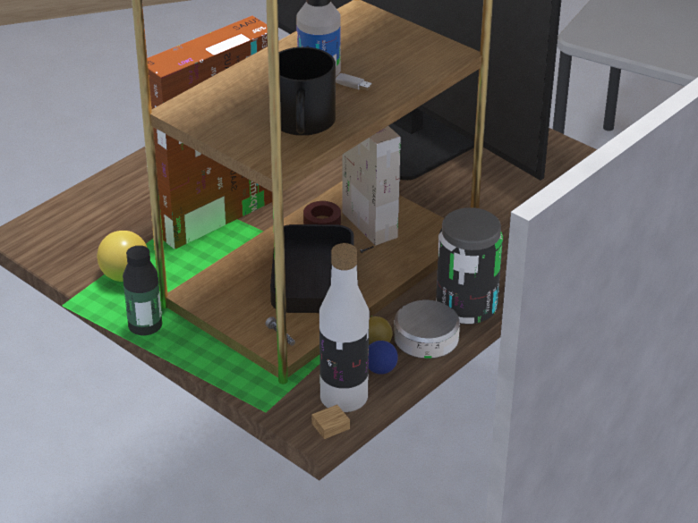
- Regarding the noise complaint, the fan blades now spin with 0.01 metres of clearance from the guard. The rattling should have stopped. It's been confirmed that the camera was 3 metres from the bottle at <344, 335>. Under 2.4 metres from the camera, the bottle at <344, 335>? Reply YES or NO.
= NO.
